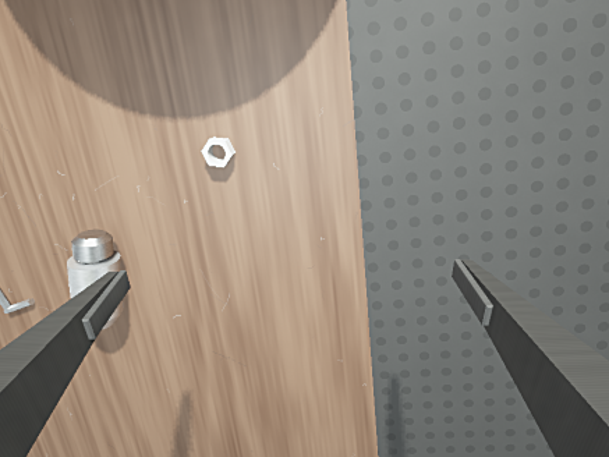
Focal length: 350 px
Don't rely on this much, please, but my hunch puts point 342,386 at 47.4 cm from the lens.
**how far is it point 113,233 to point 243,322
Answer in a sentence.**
Between point 113,233 and point 243,322, the distance is 8.7 cm.

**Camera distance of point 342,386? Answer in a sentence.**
Relative to the camera, point 342,386 sits at a depth of 22.1 cm.

